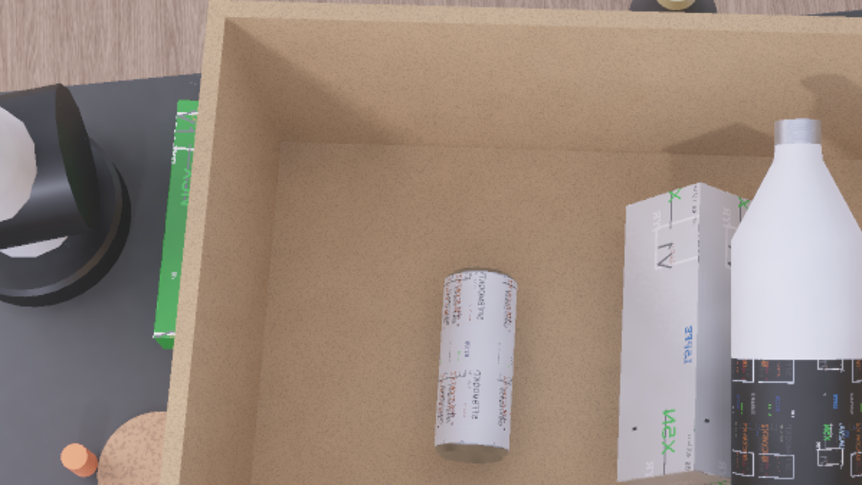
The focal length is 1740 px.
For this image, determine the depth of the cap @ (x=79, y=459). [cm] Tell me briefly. Roughly 125 cm from the viewpoint.
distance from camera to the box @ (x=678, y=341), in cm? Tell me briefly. Looks like 119.2 cm.
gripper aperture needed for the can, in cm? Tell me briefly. Close to 5.2 cm.
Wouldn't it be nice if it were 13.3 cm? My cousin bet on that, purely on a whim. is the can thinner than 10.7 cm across yes
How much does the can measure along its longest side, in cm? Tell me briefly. That's around 13.8 cm.
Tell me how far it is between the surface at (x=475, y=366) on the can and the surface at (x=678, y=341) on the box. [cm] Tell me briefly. That's roughly 14.5 cm.
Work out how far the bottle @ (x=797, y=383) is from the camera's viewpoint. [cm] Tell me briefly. Close to 111.2 cm.
